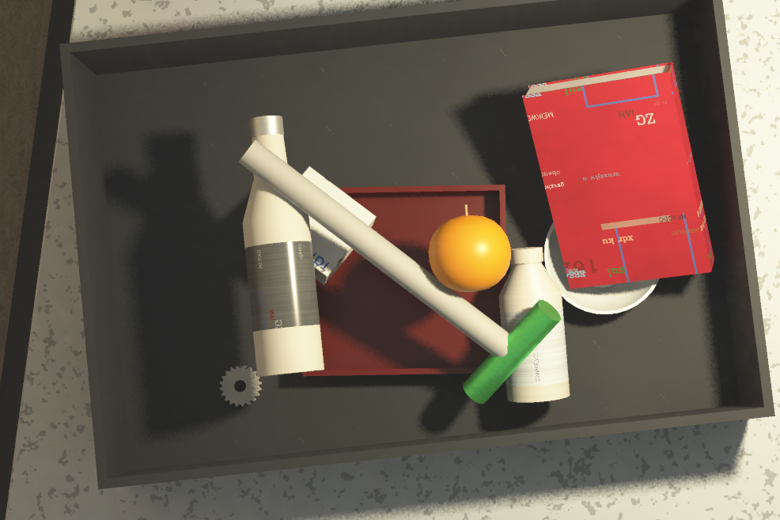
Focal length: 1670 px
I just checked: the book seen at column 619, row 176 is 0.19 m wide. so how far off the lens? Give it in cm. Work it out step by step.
Real size = 19.0 cm, as given
Edges: (547, 194), (693, 162)
Size in pixels = √((693 − 547)² + (194 − 162)²) = 149 px
Distance from the camera = focal length × real size ÷ size in pixels = 1670 × 19.0 ÷ 149 = 213.0 cm
